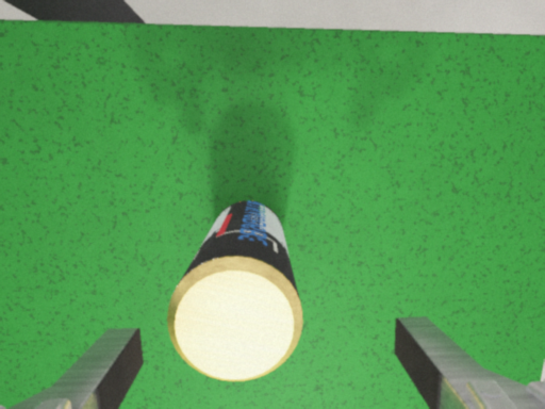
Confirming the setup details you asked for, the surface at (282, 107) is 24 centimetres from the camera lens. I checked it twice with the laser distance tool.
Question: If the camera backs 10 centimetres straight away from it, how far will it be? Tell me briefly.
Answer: That comes to 34 centimetres.

